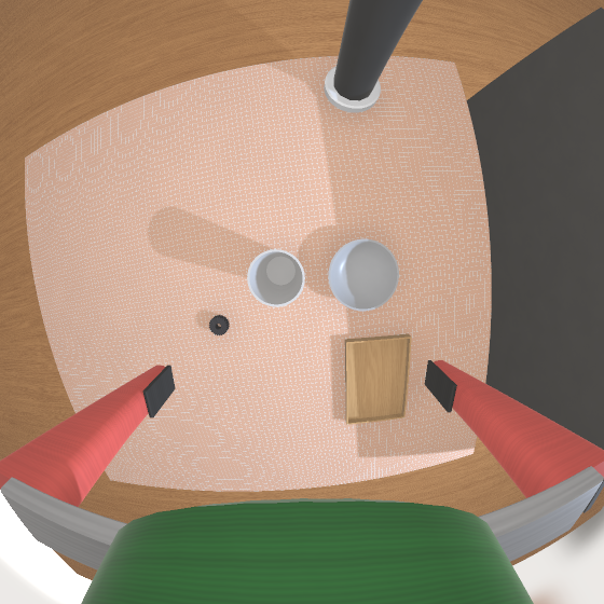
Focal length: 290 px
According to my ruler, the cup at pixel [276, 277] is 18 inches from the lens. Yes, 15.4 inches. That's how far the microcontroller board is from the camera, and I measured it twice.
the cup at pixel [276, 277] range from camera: 18 inches
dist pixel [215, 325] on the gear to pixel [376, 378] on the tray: 11.4 inches
